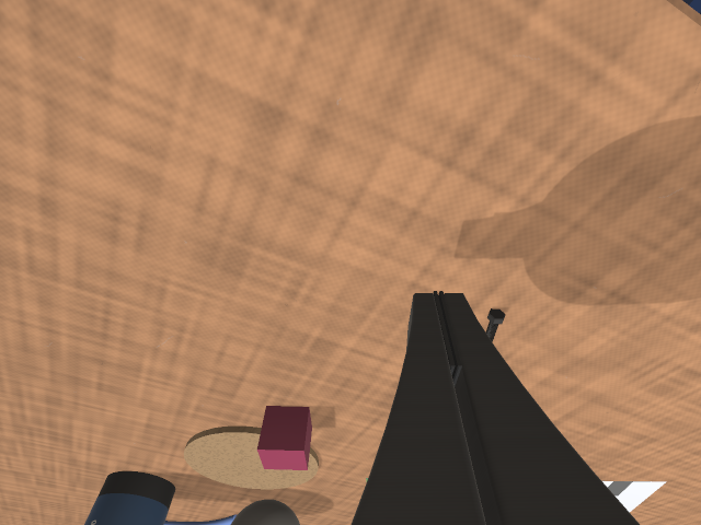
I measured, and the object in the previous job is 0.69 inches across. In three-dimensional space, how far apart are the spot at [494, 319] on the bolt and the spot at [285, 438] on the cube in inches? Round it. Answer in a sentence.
A string stretched from the spot at [494, 319] on the bolt to the spot at [285, 438] on the cube would measure 5 inches.
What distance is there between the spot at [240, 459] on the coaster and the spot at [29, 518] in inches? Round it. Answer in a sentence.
In the real scene, the spot at [240, 459] on the coaster and the spot at [29, 518] are separated by 11 inches, point to point.
